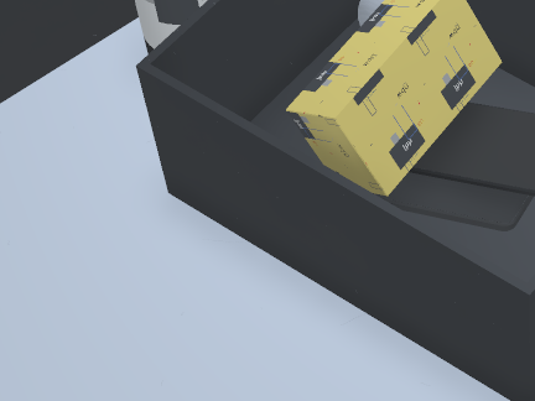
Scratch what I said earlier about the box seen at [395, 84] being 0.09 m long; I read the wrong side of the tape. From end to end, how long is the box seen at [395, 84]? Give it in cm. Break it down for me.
Depth ≈ 155.6 cm
Opposite edges: (325, 165), (468, 6)
Size in pixels = √((468 − 325)² + (165 − 6)²) = 214 px
Focal length ≈ 1910 px
Physical size = depth × size in pixels ÷ focal length = 155.6 × 214 ÷ 1910 = 17.4 cm
